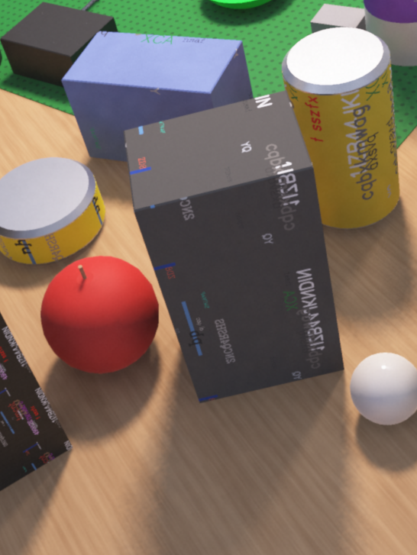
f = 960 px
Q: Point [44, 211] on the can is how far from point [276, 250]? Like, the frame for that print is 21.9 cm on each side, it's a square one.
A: It's about 23.6 cm.
